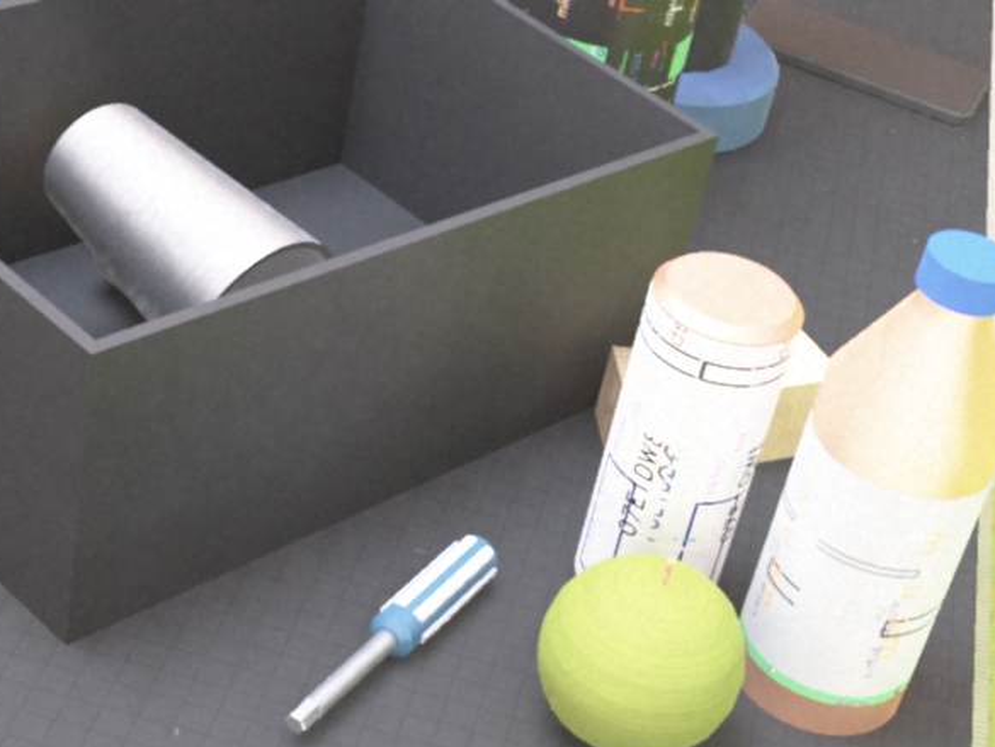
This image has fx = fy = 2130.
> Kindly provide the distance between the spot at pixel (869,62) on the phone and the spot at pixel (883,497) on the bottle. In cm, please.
About 55.8 centimeters.
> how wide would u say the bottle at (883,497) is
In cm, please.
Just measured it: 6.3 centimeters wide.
6.3 centimeters.
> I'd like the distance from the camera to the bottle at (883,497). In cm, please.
About 69.3 centimeters.
